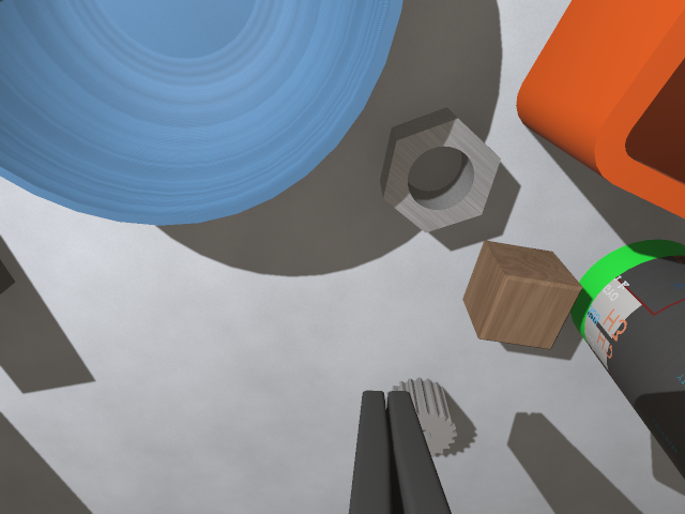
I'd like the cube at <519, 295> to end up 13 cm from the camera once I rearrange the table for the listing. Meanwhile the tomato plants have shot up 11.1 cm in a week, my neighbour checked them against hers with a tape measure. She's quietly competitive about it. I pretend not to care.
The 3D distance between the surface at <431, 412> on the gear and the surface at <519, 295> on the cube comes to 8.1 cm.
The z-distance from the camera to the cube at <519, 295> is 17.7 cm.
